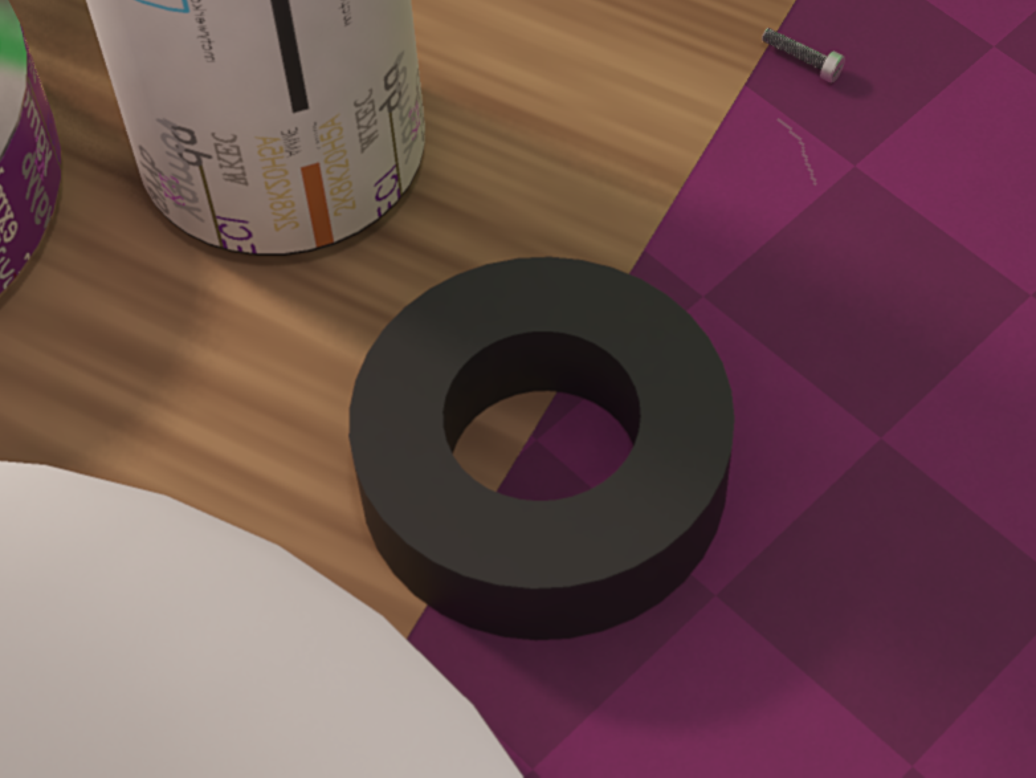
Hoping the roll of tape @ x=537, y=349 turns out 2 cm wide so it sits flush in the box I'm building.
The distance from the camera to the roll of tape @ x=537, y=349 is 34 cm.
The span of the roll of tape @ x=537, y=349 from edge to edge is 6 cm.
